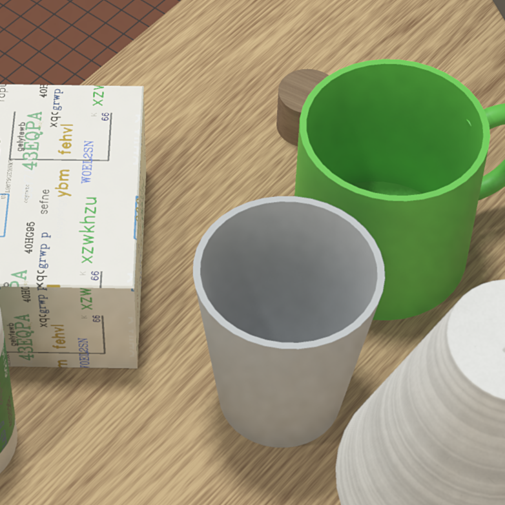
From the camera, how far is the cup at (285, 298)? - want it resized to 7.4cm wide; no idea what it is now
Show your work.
Real span ≈ 7.5 cm
Edge pixels: (206, 337), (378, 301)
Apparent span = √((378 - 206)² + (337 - 301)²) = 176 px
Focal length ≈ 1810 px
Depth = focal length × real span / apparent span = 1810 × 7.5 / 176 = 77.1 cm
